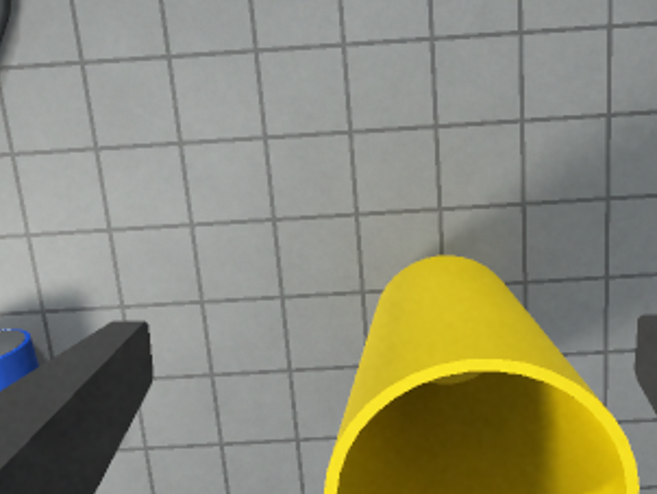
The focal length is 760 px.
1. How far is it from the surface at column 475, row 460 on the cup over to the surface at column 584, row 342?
Approximately 0.068 meters
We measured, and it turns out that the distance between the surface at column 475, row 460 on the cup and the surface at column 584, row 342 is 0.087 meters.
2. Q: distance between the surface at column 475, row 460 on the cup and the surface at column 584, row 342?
0.087 meters
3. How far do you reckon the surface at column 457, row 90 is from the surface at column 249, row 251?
Approximately 0.12 meters
